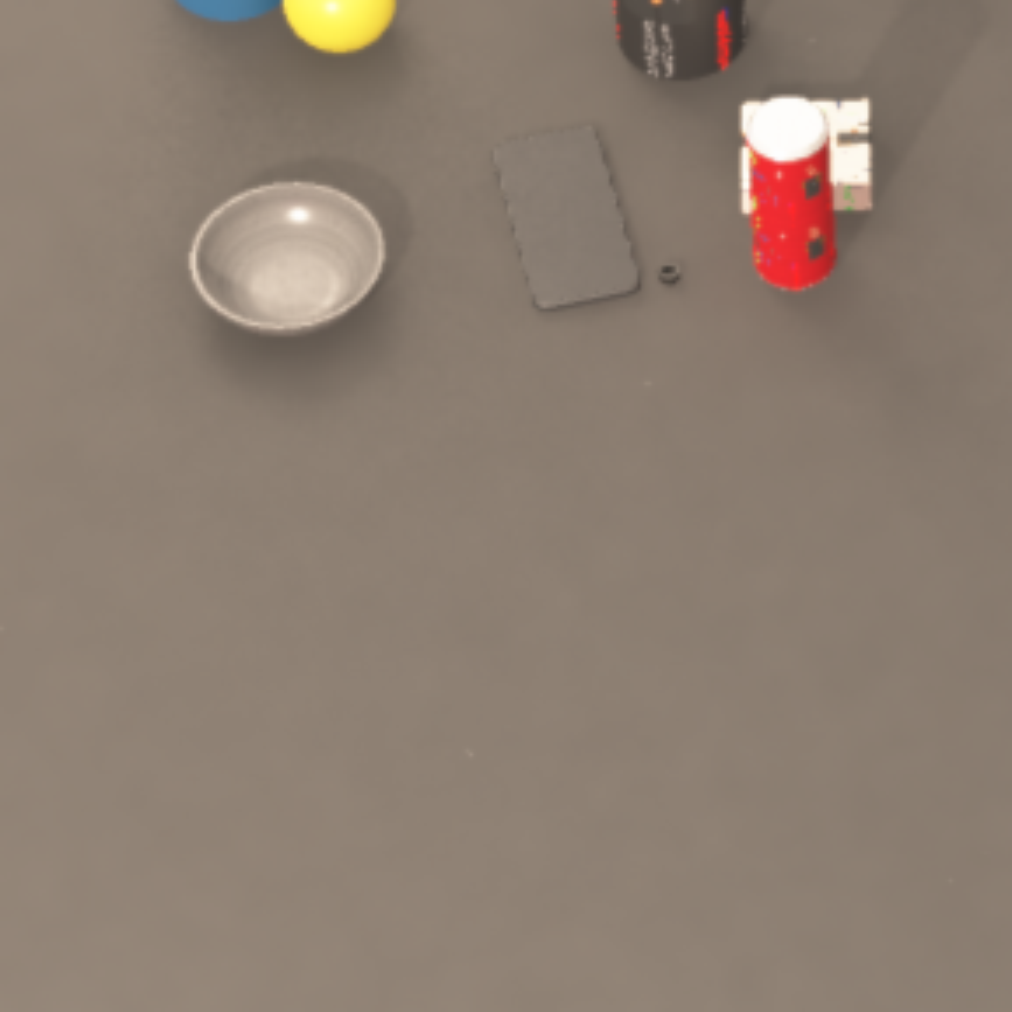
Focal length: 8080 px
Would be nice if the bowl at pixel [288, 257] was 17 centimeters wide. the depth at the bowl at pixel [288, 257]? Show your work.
Actual span ~ 12.2 cm
Opposite edges: (194, 259), (383, 259)
Apparent span = 383 - 194 = 189 px
Depth = focal length * actual span / apparent span = 8080 * 12.2 / 189 = 521.6 cm
